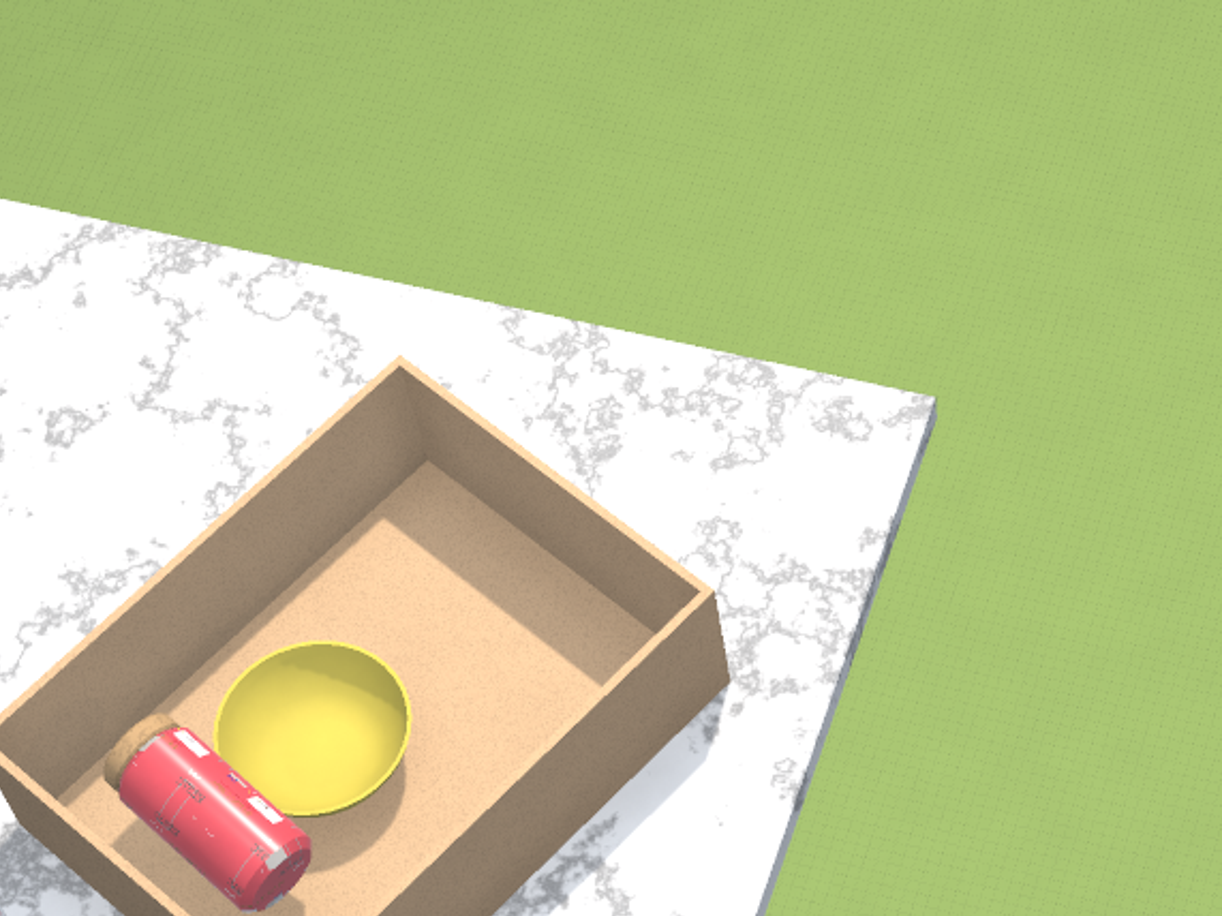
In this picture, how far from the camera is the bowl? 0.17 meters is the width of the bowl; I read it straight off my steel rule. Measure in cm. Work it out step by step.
Real size ≈ 17.0 cm, as given
Edge pixels: (254, 786), (381, 659)
Size in the image = sqrt((381 - 254)^2 + (786 - 659)^2) = 180 px
Focal length ≈ 3460 px
Depth = focal length * real size / size in the image = 3460 * 17.0 / 180 = 326.8 cm
